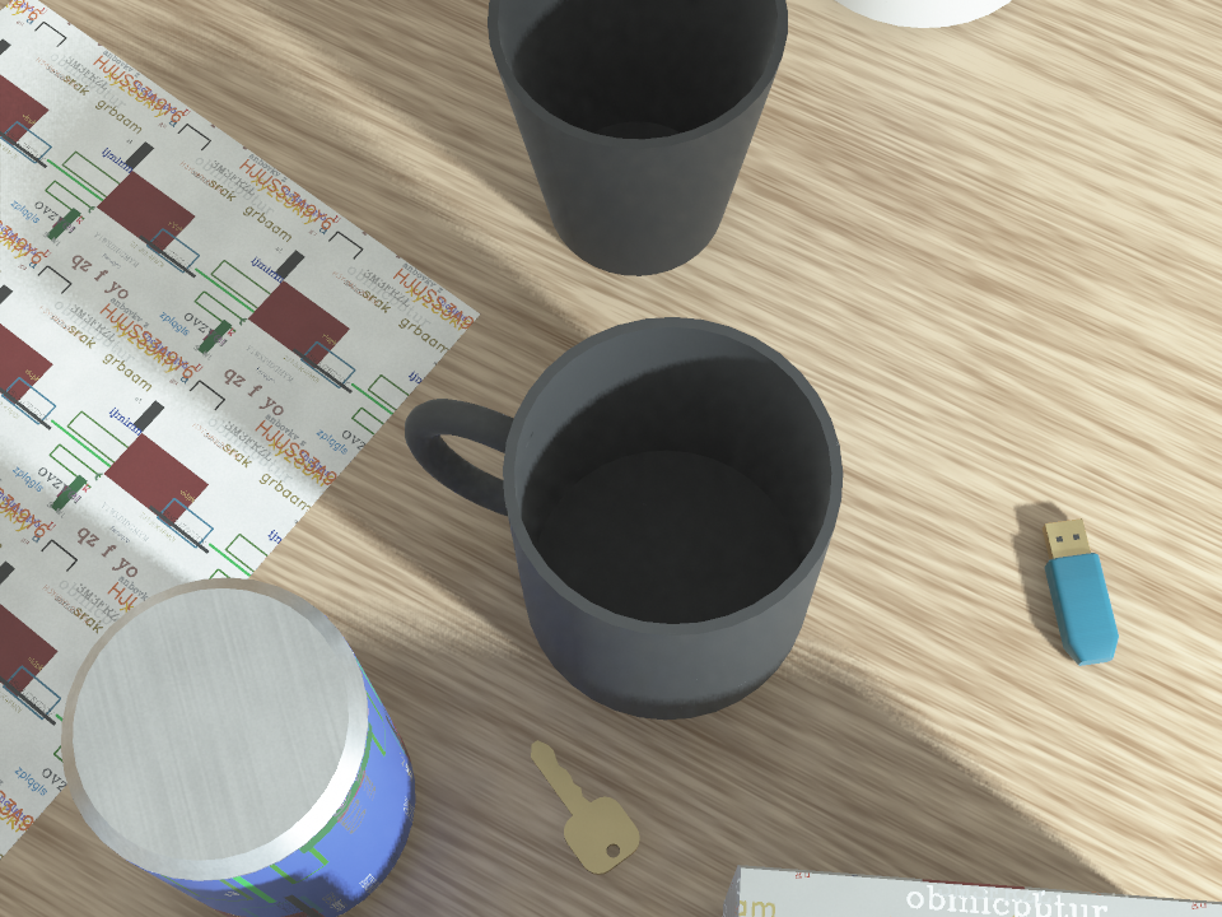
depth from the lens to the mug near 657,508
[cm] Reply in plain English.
Seen from the camera, the mug near 657,508 lies at a depth of 55.5 cm.

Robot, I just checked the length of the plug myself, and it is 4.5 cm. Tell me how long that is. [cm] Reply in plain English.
The longest visible dimension of the plug is 4.5 cm.

